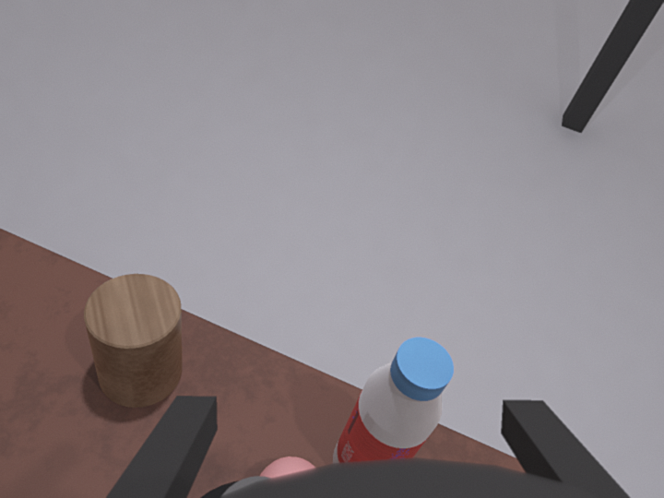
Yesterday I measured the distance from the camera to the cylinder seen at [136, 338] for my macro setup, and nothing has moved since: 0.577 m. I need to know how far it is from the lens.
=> 0.577 m
